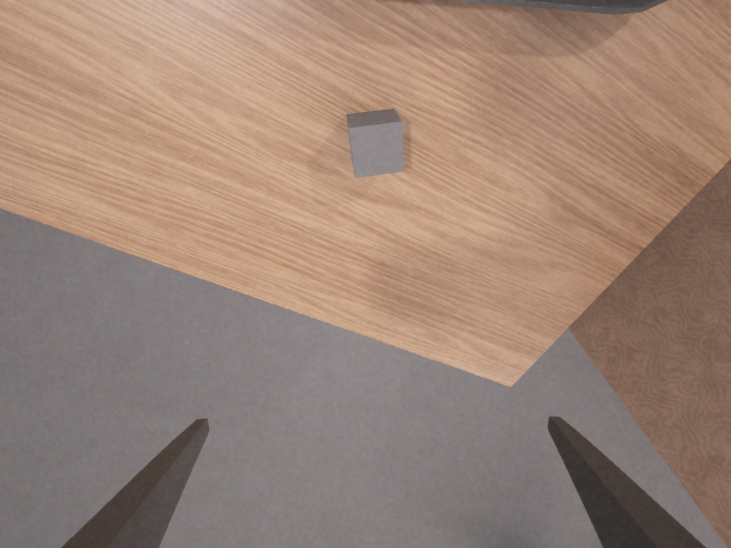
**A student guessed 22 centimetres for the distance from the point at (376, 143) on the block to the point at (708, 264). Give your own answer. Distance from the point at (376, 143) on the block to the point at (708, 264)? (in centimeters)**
54

